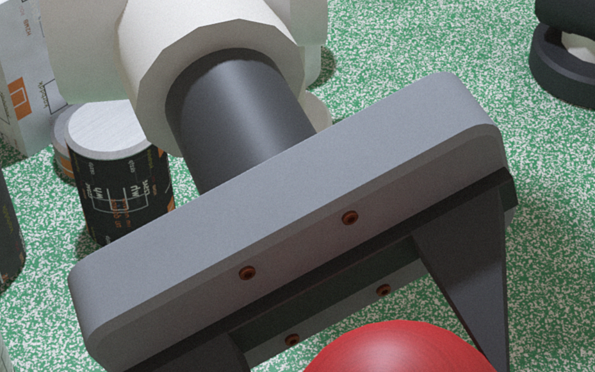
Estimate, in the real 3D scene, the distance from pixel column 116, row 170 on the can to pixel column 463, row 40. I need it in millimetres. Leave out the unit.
433
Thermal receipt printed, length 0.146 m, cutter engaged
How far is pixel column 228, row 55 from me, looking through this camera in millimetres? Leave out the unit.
334
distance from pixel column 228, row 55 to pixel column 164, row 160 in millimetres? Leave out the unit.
411
